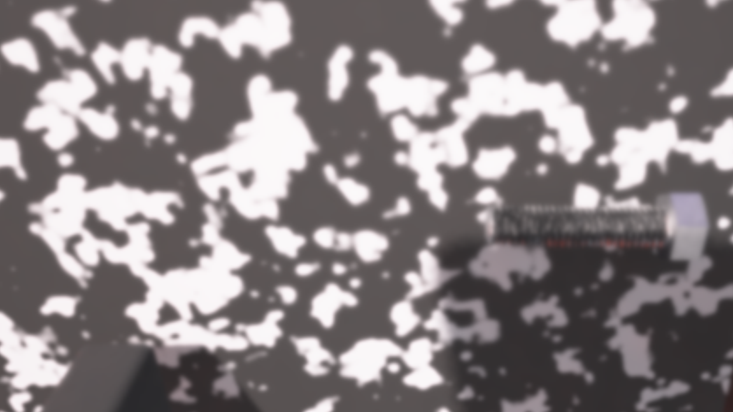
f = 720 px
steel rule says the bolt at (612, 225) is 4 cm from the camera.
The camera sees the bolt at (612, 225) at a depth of 4 cm.
